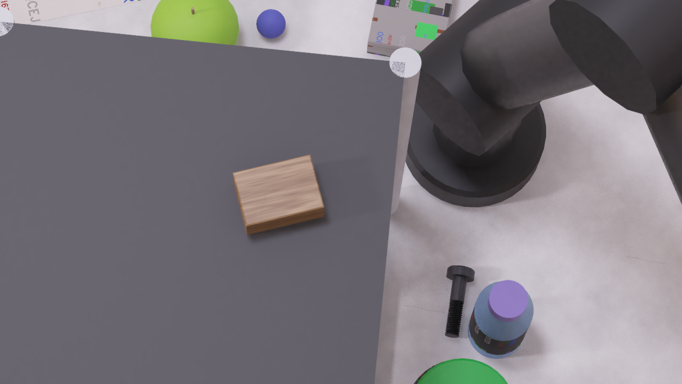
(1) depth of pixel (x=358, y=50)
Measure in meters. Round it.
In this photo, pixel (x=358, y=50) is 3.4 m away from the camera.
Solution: 3.4 m
